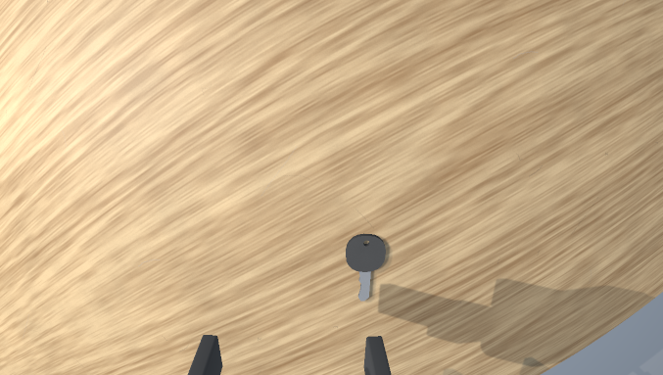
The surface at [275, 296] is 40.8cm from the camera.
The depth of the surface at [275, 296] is 40.8cm.
